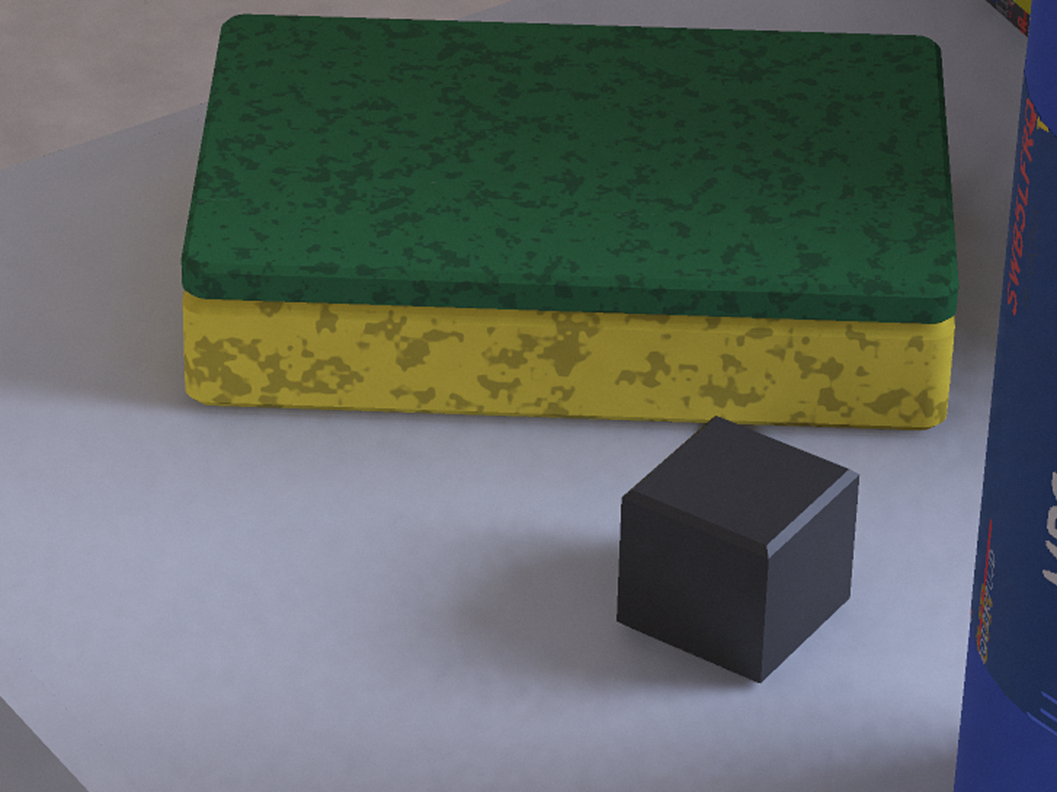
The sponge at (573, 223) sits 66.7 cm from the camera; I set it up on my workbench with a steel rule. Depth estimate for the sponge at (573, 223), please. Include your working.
Depth = 66.7 cm (given)
Answer: 66.7 cm
